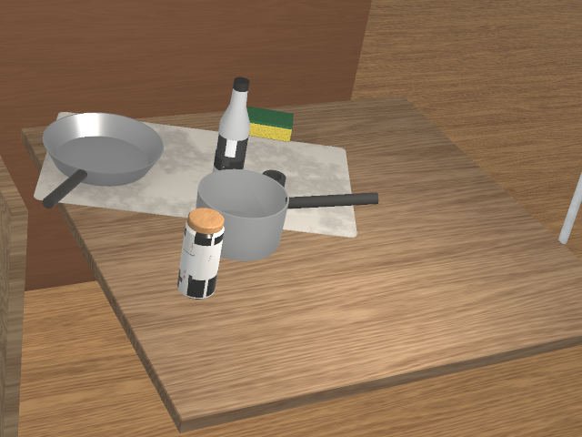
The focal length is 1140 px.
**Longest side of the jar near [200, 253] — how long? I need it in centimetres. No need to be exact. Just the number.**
16

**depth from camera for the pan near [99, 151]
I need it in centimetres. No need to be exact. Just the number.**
233

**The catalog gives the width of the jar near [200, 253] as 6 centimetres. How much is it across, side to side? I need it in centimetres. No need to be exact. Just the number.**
6

